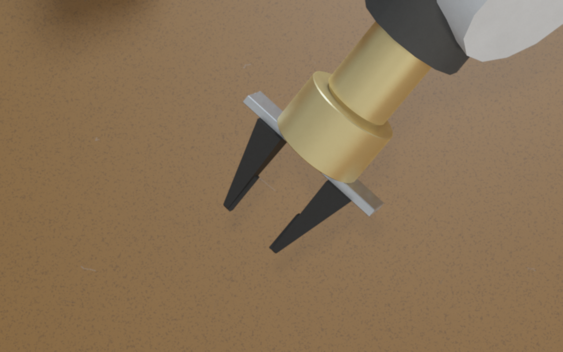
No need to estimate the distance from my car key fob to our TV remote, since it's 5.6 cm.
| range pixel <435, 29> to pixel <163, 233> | 36 cm |
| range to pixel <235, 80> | 122 cm |
